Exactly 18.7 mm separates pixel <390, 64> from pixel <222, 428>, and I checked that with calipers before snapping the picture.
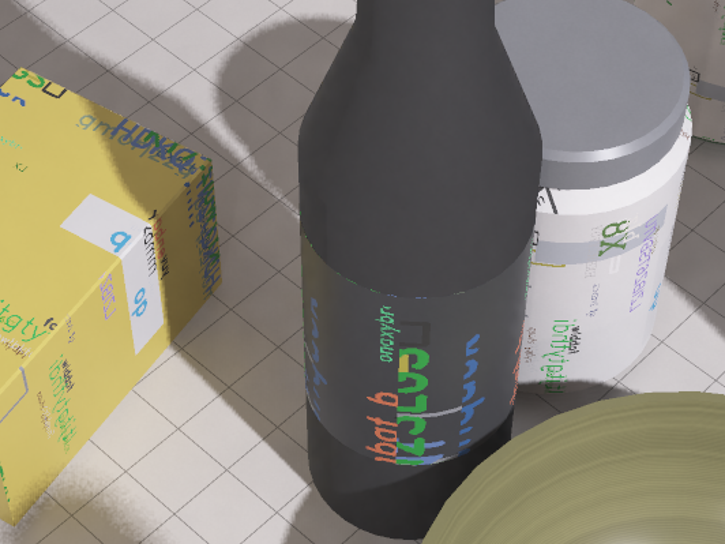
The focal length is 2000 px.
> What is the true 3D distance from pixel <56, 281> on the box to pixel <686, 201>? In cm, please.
21.8 centimeters
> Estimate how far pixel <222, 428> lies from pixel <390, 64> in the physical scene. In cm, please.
About 18.7 centimeters, going by the photo. Is 18.7 mm a typo?
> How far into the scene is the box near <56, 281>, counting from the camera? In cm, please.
56 centimeters
